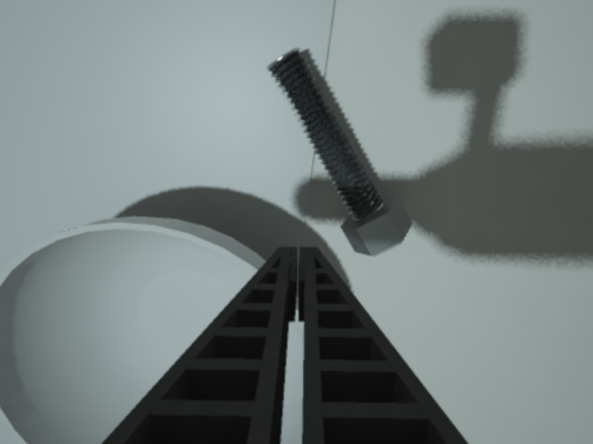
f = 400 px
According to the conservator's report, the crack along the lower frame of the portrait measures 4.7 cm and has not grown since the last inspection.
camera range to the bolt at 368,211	21.3 cm
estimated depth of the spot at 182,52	21.6 cm
